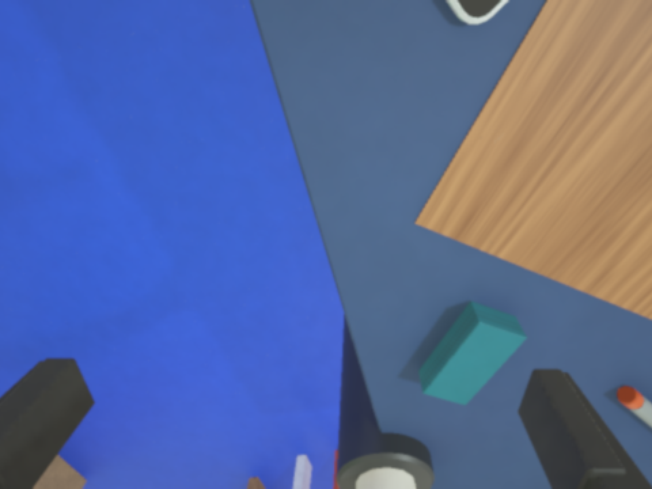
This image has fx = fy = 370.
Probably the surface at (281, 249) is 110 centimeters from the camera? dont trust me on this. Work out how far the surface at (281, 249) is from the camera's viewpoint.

about 119.3 centimeters

